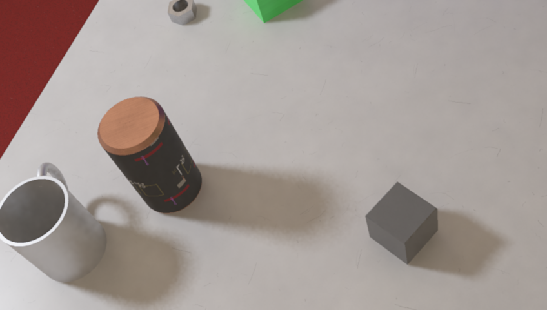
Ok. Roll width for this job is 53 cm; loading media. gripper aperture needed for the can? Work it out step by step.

Distance from the camera ≈ 63.5 cm
Opposite edges: (123, 174), (179, 136)
Span in pixels = √((179 − 123)² + (174 − 136)²) = 68 px
Focal length ≈ 670 px
Real span = distance from the camera × span in pixels / focal length = 63.5 × 68 / 670 = 6.4 cm
